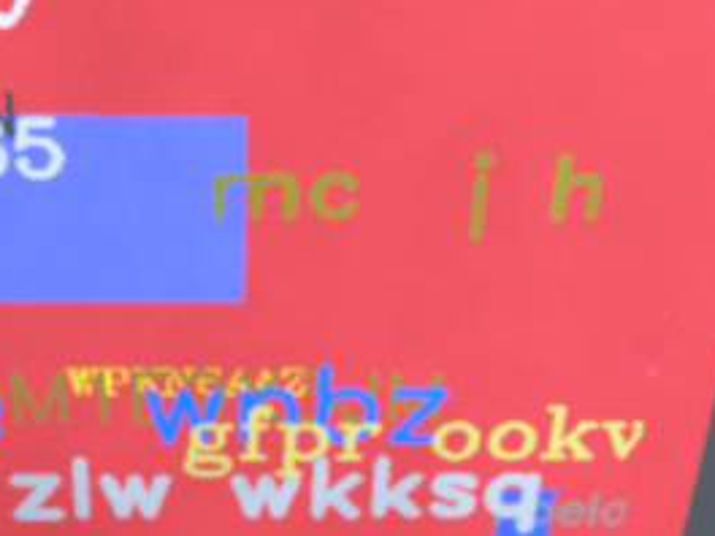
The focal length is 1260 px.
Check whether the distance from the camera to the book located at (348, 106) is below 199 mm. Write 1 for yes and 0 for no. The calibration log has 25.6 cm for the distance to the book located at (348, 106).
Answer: 0
